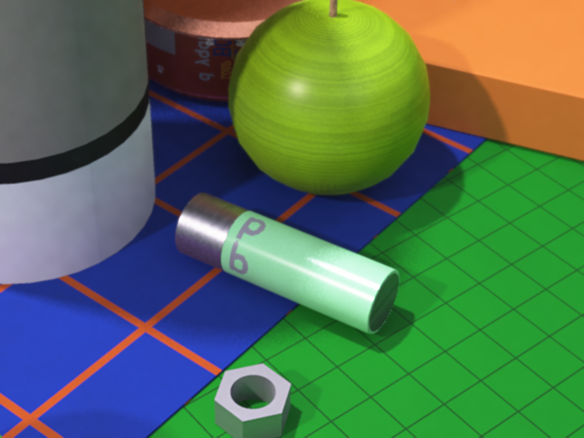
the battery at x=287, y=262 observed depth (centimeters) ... 37
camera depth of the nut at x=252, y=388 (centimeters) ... 35
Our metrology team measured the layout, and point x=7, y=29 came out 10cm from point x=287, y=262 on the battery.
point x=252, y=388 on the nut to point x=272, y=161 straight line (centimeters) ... 8
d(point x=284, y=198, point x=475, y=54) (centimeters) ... 8
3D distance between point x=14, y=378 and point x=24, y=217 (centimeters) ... 5
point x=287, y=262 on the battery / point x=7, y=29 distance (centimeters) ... 10
